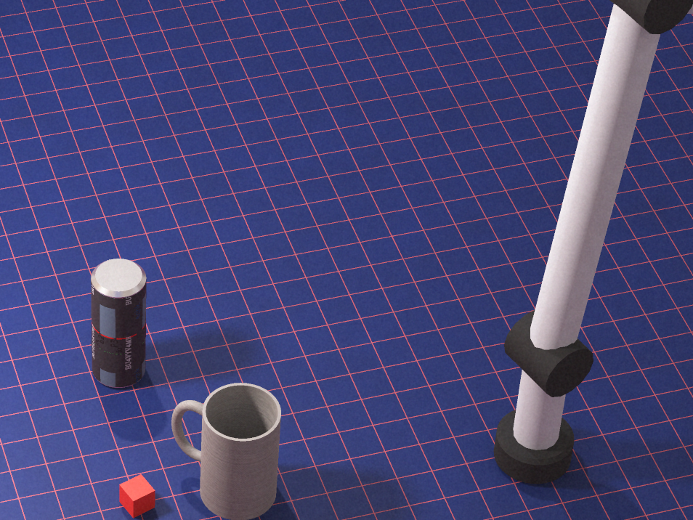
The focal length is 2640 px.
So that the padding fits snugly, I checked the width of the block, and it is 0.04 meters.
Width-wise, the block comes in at 0.04 meters.
